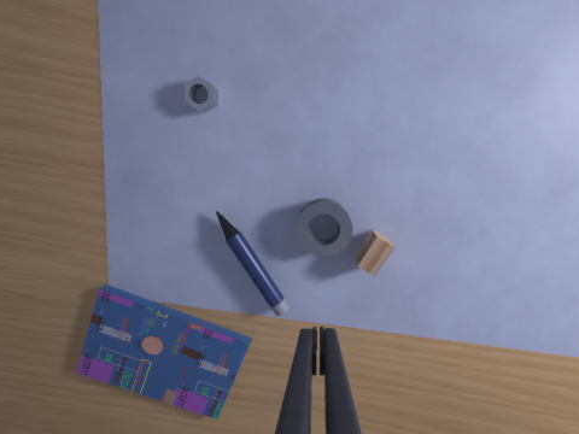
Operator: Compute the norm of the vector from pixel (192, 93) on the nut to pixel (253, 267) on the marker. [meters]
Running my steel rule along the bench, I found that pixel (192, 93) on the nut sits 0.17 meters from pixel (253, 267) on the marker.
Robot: 0.17
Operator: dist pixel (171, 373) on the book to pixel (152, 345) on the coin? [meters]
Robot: 0.041
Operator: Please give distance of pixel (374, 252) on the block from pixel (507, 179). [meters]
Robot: 0.15
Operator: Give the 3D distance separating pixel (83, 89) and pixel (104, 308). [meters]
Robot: 0.219
